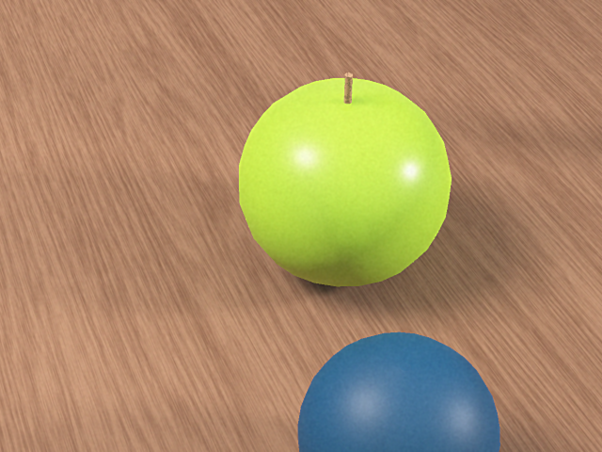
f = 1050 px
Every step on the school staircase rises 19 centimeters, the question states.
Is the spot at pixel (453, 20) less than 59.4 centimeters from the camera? yes
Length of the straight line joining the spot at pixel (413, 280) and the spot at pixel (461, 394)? 10.5 centimeters
